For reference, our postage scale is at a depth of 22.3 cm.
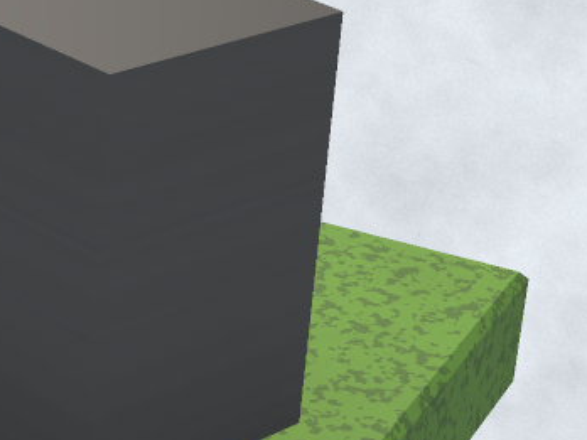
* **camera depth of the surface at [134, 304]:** 37.9 cm
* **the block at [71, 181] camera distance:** 36.9 cm
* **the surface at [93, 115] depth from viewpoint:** 36.1 cm
